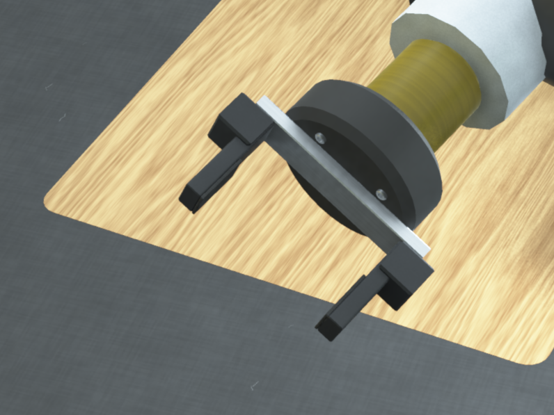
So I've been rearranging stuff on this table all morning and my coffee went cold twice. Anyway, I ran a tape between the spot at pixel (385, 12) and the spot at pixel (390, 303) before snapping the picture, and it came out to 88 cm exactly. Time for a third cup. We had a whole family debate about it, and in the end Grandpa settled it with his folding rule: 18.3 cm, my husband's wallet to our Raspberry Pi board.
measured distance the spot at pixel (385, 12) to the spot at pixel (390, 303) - 88 cm.
